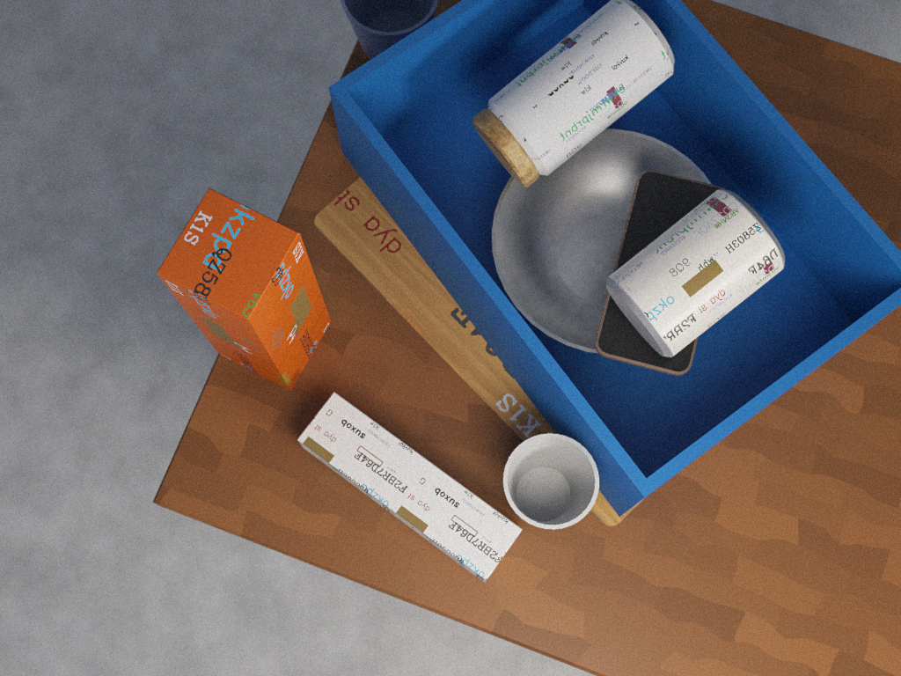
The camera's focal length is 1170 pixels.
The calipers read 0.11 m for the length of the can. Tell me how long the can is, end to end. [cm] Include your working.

Real size = 11.0 cm (given)
Answer: 11.0 cm
